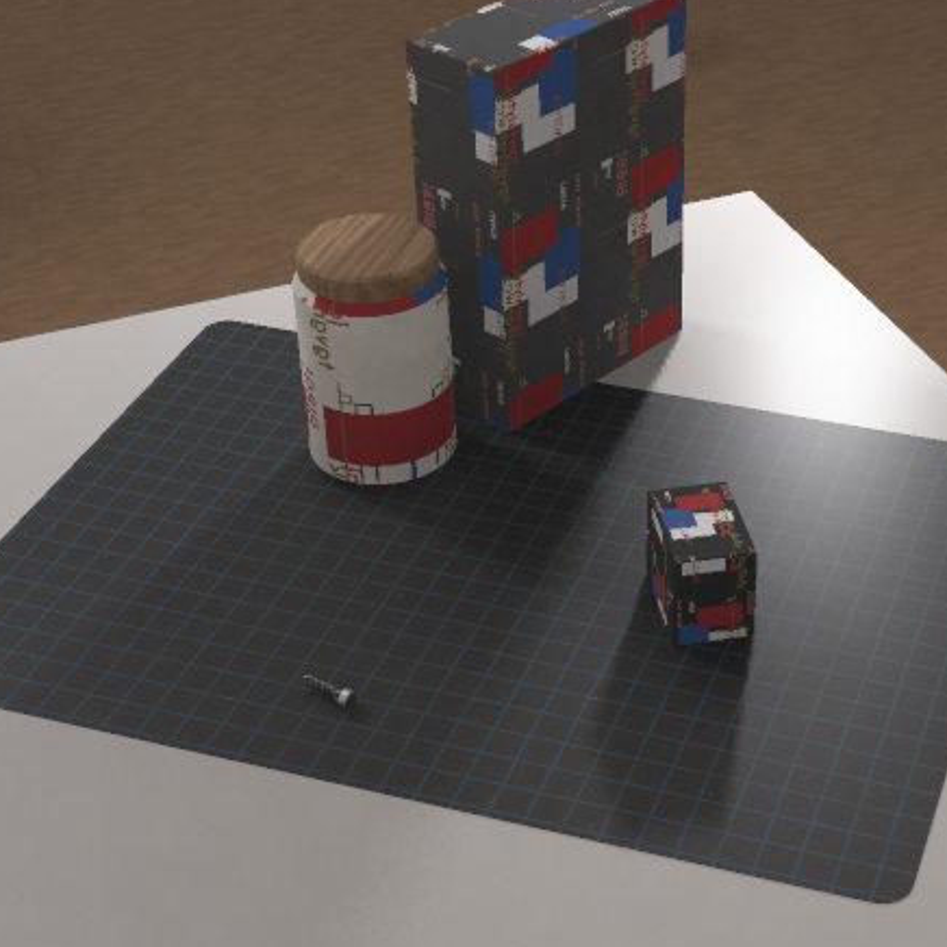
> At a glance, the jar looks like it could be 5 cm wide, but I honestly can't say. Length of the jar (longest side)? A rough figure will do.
Somewhere around 14 cm.
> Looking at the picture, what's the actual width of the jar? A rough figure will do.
Looks like 8 cm.
